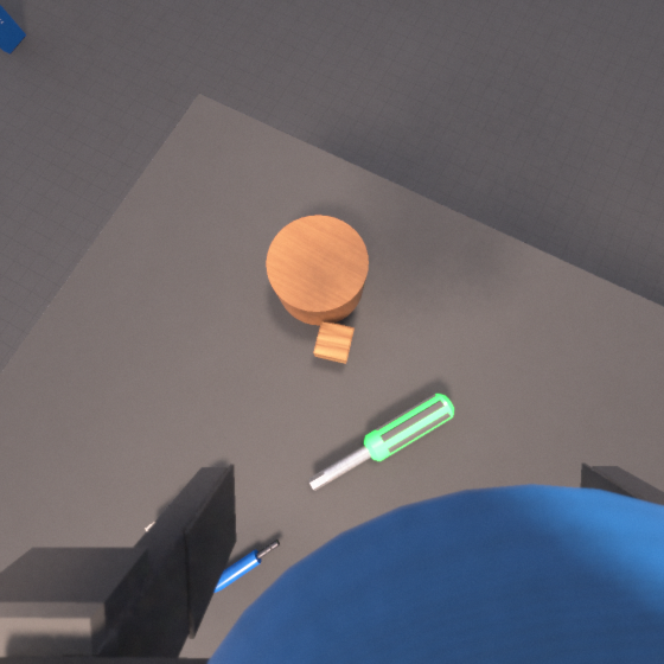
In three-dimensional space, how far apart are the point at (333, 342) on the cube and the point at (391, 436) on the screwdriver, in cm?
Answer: roughly 6 cm
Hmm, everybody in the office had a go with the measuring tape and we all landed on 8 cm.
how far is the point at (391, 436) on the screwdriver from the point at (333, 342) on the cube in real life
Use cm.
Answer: 8 cm
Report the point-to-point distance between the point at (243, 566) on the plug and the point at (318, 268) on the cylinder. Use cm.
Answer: roughly 22 cm
